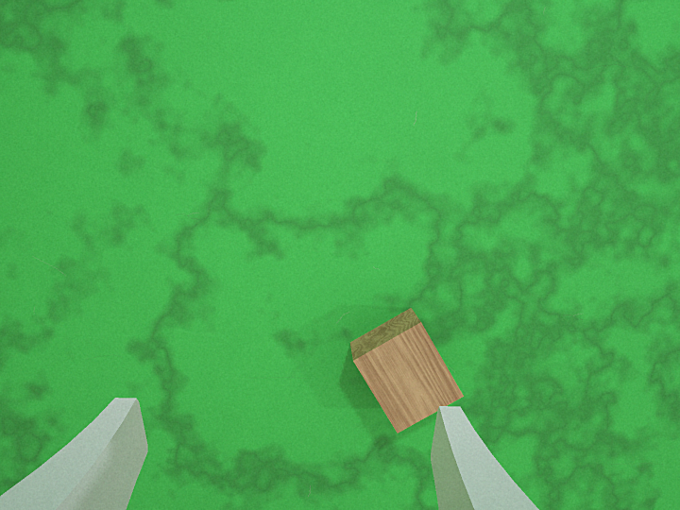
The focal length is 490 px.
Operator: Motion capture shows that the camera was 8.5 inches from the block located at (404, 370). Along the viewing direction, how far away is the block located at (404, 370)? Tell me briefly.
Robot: 8.5 inches from the camera.
